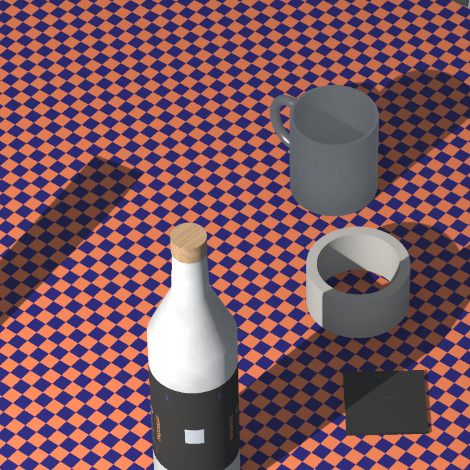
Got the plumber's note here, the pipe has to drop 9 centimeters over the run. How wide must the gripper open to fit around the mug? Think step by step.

Distance from the camera ≈ 306.8 cm
Edge pixels: (289, 160), (377, 141)
Span in the image = √((377 − 289)² + (160 − 141)²) = 90 px
Focal length ≈ 3280 px
True span = distance from the camera × span in the image ÷ focal length = 306.8 × 90 ÷ 3280 = 8.4 cm
